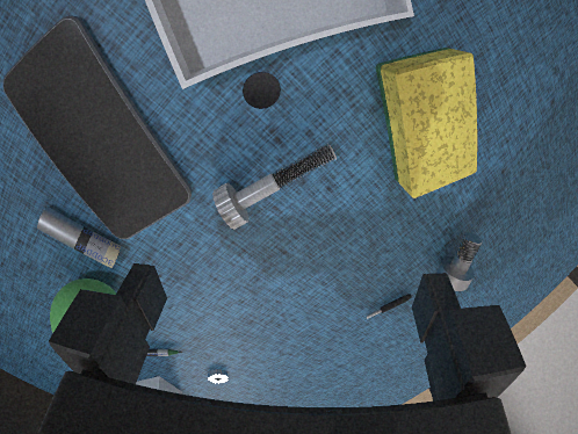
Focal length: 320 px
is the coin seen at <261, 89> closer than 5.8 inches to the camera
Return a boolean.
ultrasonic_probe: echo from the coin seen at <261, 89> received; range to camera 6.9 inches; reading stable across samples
False
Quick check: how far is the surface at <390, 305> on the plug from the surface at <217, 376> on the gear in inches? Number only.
8.3
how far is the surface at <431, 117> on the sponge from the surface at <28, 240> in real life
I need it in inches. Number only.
12.2
